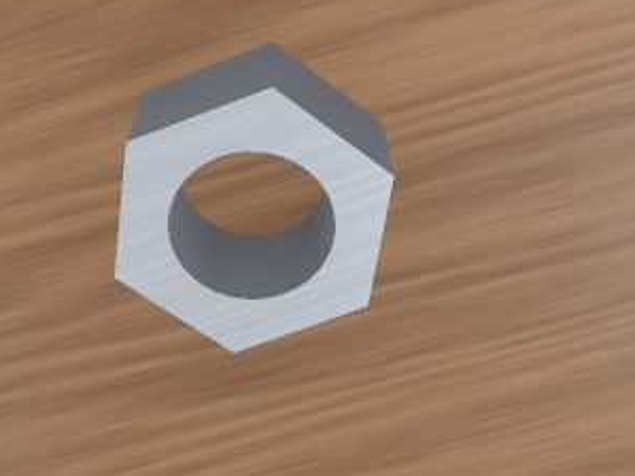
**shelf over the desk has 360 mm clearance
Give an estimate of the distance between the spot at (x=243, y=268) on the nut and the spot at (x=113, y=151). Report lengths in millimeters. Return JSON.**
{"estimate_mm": 24}

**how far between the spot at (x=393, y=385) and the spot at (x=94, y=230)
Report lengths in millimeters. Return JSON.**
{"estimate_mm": 51}

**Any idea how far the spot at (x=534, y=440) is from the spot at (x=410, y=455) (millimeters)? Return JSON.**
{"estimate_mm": 20}

